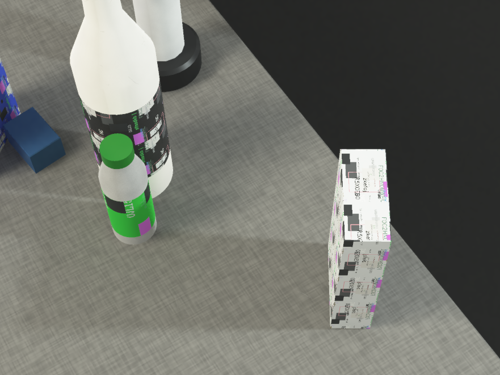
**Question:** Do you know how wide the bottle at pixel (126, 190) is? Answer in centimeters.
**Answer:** 4.4

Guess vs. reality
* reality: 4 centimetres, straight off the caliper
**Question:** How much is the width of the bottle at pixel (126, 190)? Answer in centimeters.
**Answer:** 4

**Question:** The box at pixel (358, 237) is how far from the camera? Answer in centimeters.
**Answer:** 66.8

